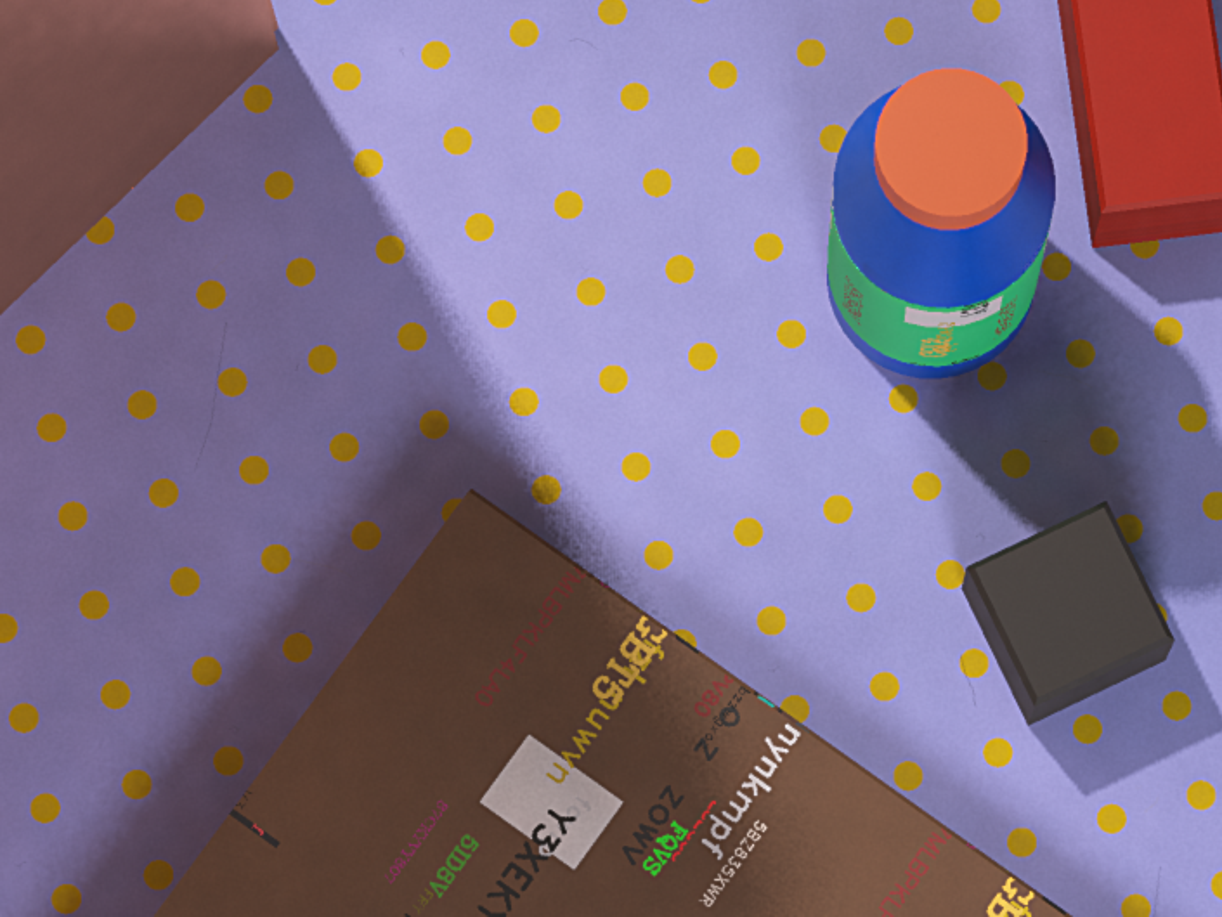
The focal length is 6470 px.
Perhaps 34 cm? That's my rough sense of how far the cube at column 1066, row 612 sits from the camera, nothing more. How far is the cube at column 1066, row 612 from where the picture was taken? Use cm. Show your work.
Physical span ~ 3.6 cm
Opposite edges: (990, 649), (1143, 576)
Span in the image = sqrt((1143 - 990)**2 + (649 - 576)**2) = 170 px
Distance = focal length * physical span / span in the image = 6470 * 3.6 / 170 = 137.0 cm
